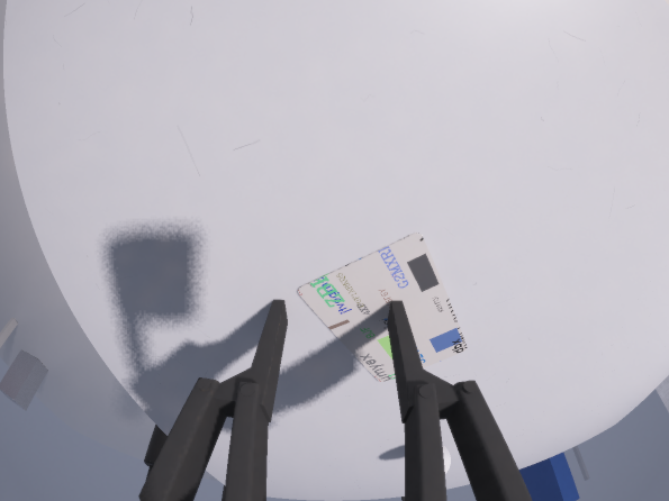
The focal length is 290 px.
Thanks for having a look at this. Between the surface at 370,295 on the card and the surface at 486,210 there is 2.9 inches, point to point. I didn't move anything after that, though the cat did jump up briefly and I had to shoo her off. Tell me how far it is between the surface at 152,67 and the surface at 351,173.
Straight line: 3.9 inches.
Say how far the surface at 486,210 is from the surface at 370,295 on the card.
I get 2.9 inches.
